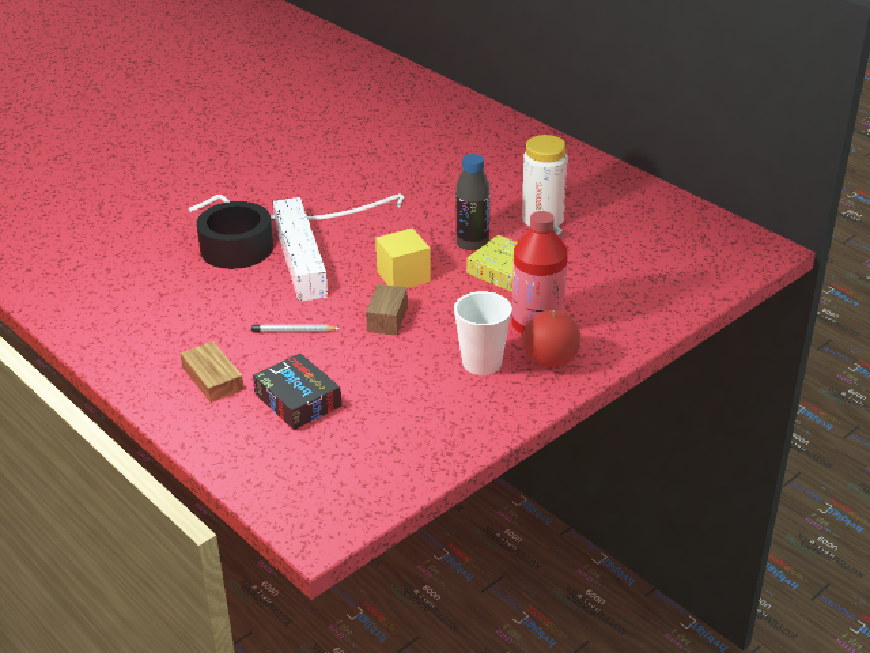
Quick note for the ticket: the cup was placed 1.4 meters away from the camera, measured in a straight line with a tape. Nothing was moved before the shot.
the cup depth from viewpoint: 1.4 meters
